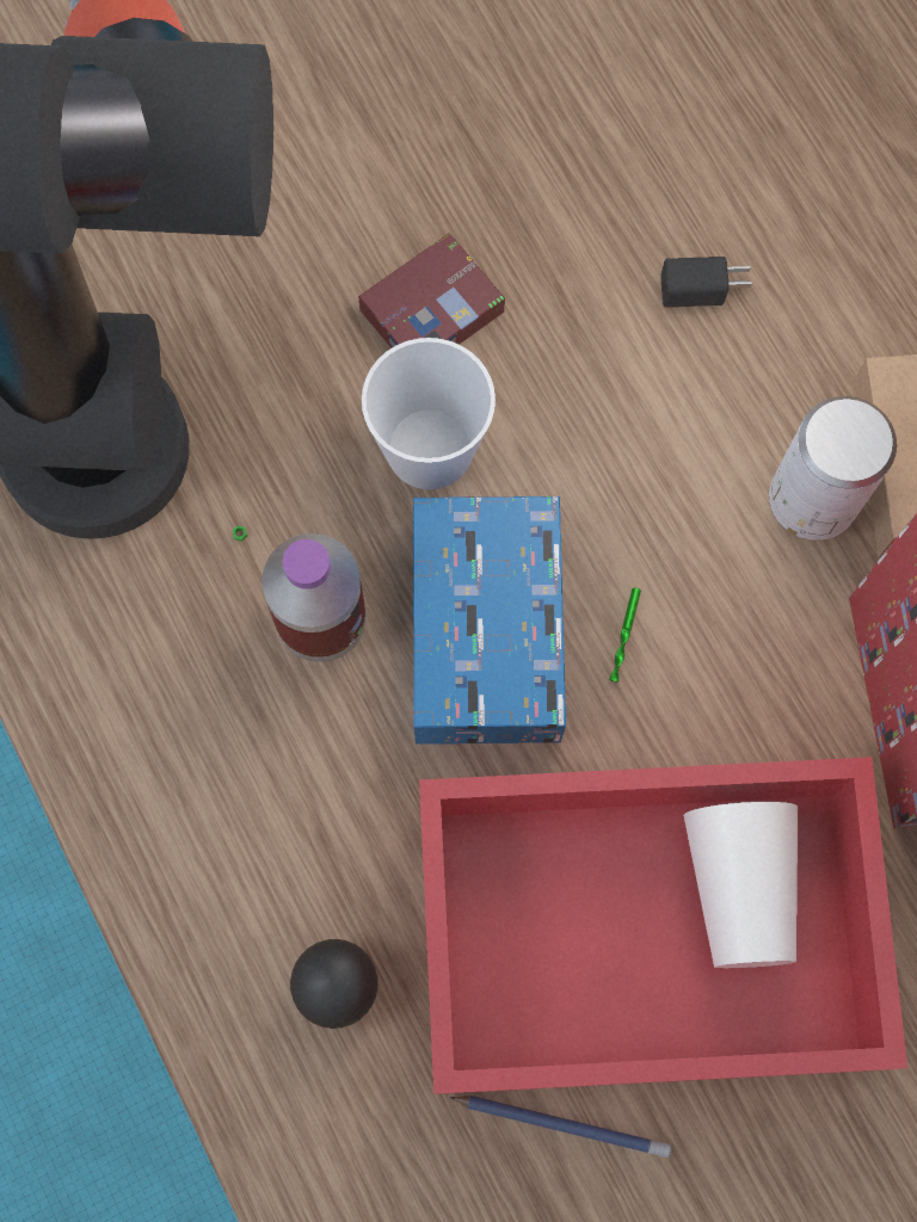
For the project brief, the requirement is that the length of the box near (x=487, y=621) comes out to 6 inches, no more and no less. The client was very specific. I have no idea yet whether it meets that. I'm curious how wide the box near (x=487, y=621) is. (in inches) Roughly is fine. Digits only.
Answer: 4
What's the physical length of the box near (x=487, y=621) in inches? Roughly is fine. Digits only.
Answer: 7
